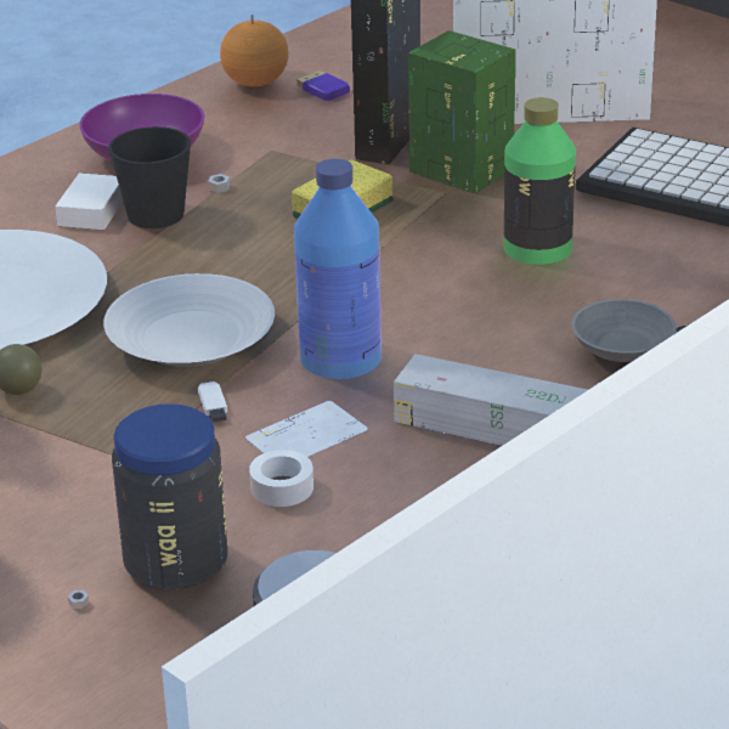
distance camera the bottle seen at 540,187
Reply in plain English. Around 1.8 metres.
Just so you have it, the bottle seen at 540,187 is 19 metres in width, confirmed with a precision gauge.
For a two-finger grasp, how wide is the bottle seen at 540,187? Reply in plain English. Roughly 0.06 metres. The 19 metres figure must have the wrong number or unit.
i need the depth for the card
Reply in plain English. 1.63 metres or so.
